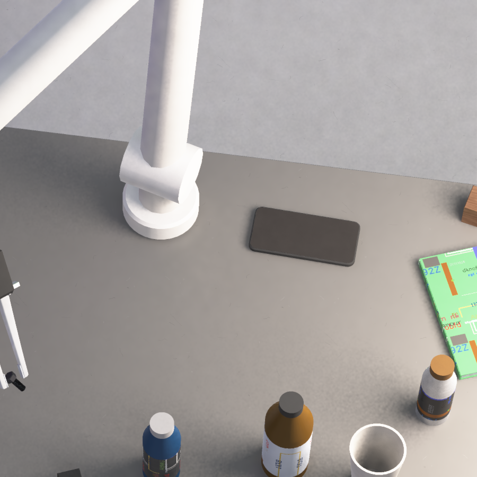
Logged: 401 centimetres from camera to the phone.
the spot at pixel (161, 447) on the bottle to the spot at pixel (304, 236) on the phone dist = 52 centimetres.
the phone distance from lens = 401 centimetres.
